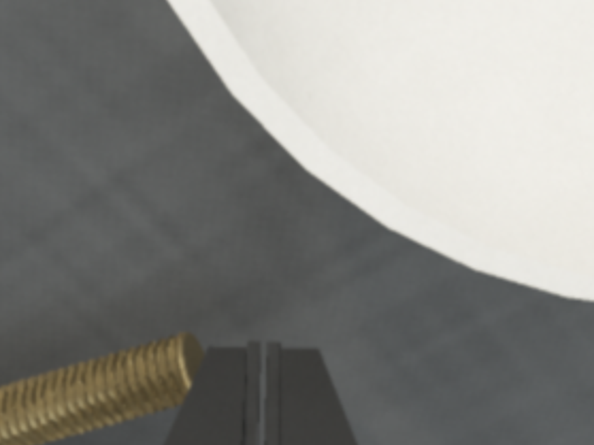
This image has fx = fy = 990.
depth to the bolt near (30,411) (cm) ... 14.2
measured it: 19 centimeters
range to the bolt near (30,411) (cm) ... 19
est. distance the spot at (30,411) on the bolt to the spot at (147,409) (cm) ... 2.3
